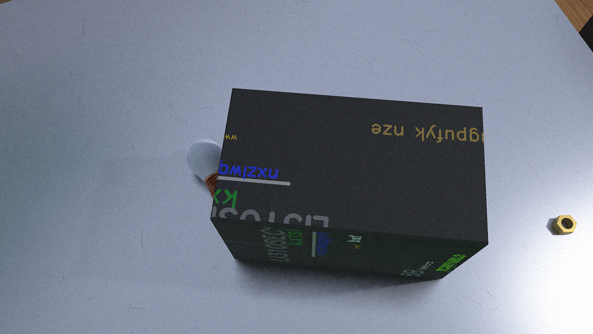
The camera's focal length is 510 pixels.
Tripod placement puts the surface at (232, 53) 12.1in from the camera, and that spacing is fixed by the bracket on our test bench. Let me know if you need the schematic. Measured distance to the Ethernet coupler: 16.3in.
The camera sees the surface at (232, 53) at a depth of 12.1in.
